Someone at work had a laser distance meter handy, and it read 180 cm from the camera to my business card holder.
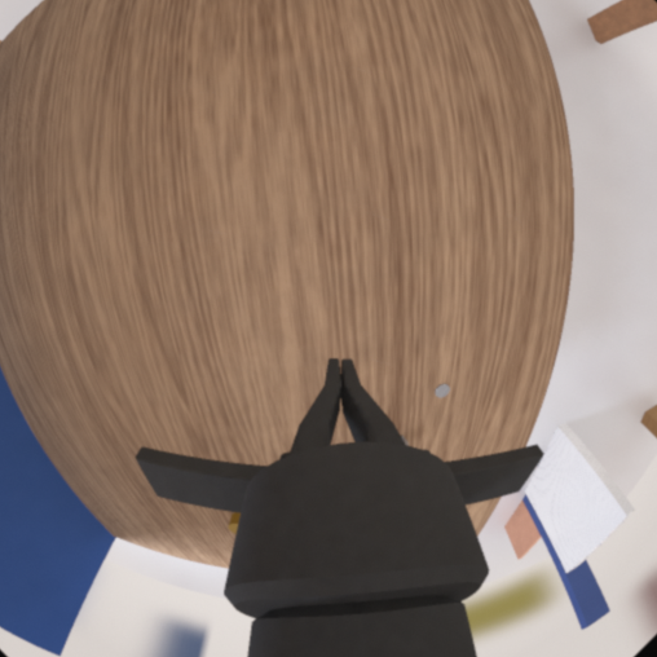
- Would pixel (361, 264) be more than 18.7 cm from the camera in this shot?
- yep
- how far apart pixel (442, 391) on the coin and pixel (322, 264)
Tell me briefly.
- Roughly 20.7 cm.
